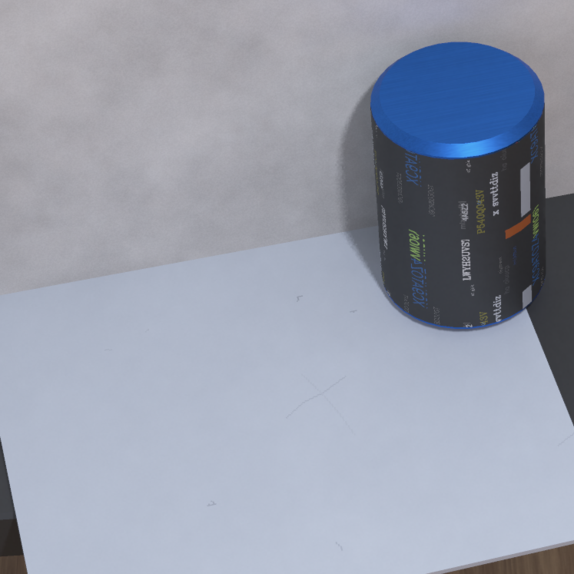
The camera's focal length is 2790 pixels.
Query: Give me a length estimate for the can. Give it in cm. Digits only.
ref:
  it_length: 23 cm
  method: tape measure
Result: 23
